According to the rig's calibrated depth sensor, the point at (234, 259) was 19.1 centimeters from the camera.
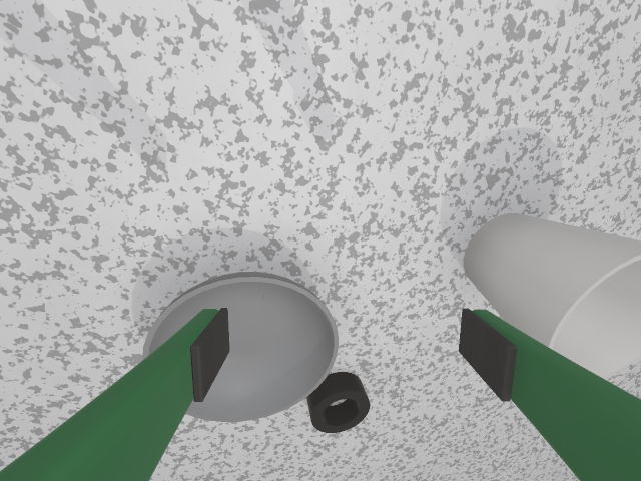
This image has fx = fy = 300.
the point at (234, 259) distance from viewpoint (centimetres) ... 19.1
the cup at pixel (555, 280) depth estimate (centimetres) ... 15.7
